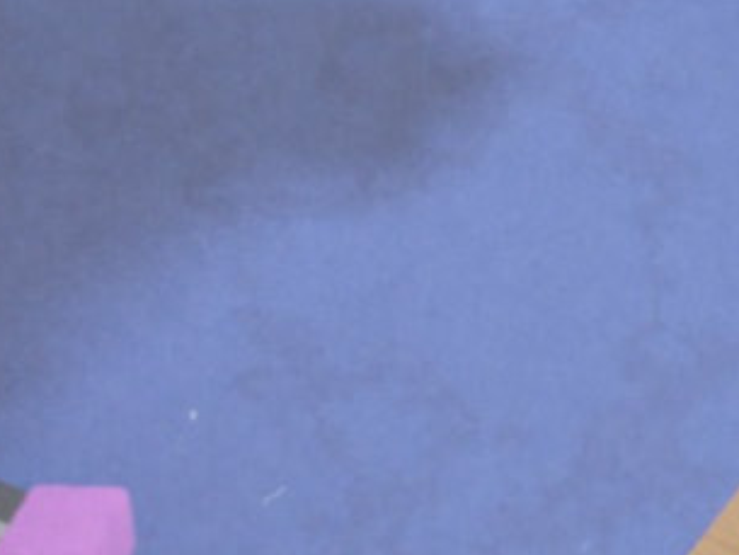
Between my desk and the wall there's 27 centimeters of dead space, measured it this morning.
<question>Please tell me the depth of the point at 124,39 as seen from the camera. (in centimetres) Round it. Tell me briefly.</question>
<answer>Roughly 33 centimeters from the viewpoint.</answer>
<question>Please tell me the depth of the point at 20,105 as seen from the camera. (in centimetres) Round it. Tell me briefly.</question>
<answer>It's about 35 centimeters away.</answer>
